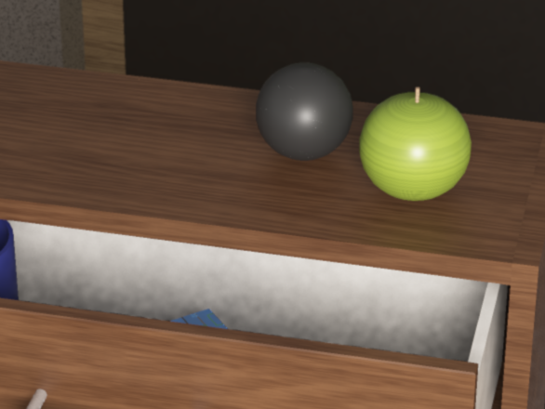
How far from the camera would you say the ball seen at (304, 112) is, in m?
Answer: 1.43
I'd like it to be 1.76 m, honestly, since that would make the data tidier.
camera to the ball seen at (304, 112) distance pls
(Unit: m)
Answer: 1.43
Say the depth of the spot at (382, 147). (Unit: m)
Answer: 1.39
